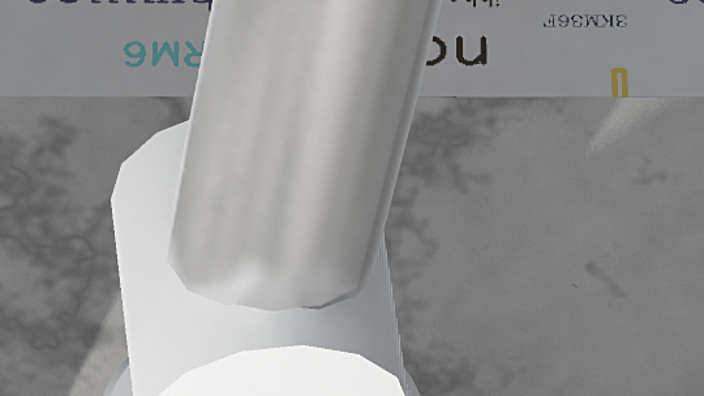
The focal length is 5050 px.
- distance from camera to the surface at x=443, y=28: 3.07 m
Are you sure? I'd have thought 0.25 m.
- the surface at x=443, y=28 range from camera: 3.07 m
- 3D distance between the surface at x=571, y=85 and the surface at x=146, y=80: 0.26 m
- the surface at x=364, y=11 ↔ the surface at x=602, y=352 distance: 0.37 m
